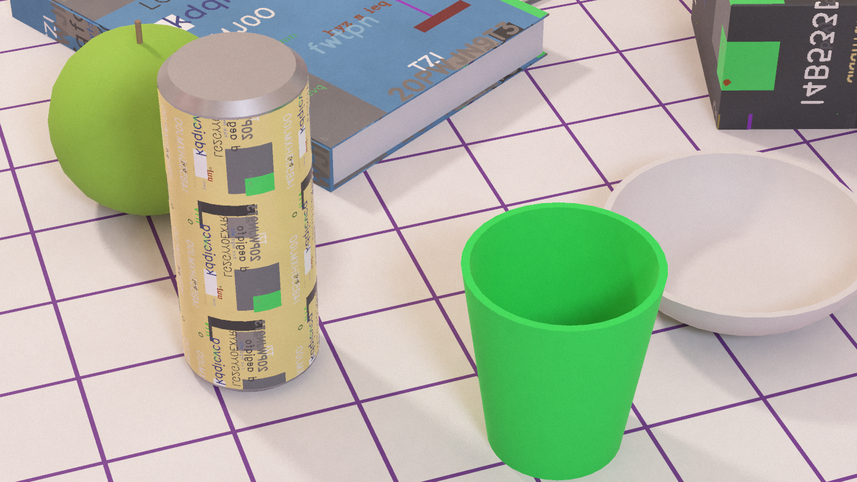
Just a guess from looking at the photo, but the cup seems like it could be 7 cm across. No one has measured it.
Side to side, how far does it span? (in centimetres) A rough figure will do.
Something like 6 cm.
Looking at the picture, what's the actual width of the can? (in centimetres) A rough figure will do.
Maybe 5 cm.
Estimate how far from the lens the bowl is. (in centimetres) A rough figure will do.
Estimated at 81 cm.
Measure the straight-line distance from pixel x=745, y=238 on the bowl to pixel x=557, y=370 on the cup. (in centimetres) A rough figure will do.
Roughly 18 cm.
